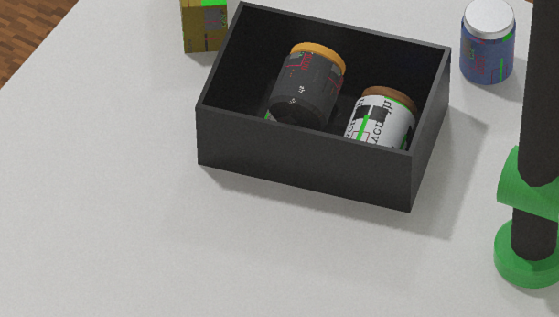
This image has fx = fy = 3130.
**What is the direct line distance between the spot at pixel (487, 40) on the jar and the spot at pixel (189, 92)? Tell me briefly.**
roughly 0.42 m

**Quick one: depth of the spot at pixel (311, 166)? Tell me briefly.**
Maybe 4.18 m.

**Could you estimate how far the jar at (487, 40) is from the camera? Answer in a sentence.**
I'd estimate 4.27 m.

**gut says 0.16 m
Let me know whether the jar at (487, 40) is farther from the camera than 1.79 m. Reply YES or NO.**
YES

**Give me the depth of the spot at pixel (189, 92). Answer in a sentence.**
I'd estimate 4.34 m.

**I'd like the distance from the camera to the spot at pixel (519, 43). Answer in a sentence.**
It's 4.39 m away.

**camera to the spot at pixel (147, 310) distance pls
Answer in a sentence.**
It's about 4.1 m away.

